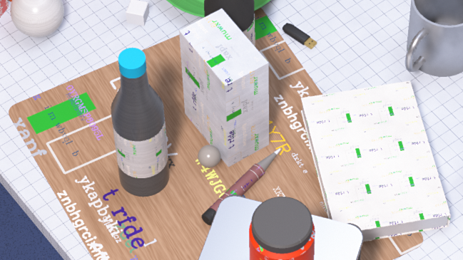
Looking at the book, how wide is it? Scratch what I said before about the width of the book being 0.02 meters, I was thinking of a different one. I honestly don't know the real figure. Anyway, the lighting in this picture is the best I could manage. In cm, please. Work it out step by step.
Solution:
Depth ≈ 215.0 cm
Opposite edges: (317, 177), (429, 148)
Span in the image = sqrt((429 - 317)^2 + (177 - 148)^2) = 116 px
Focal length ≈ 1800 px
Actual span = depth * span in the image / focal length = 215.0 * 116 / 1800 = 13.9 cm
